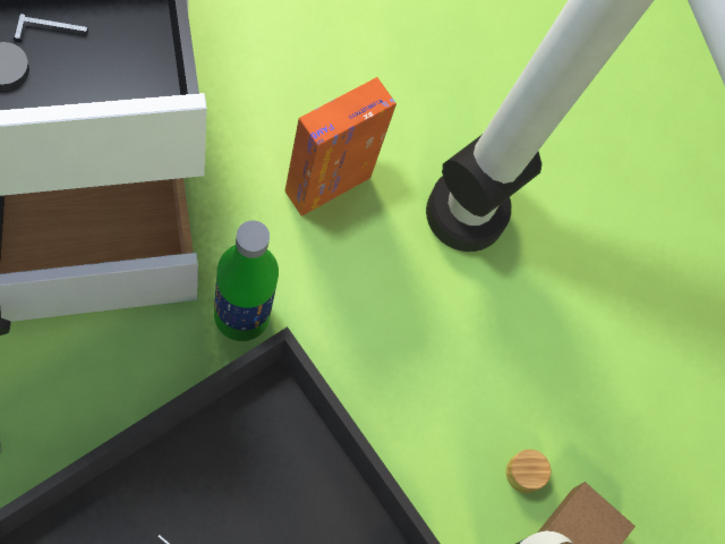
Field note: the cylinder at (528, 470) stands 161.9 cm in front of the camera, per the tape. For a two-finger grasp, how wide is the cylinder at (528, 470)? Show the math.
Depth = 161.9 cm (given)
Edge pixels: (513, 487), (544, 456)
Size in the image = sqrt((544 - 513)^2 + (487 - 456)^2) = 44 px
Focal length ≈ 1180 px
Real size = depth * size in the image / focal length = 161.9 * 44 / 1180 = 6.0 cm
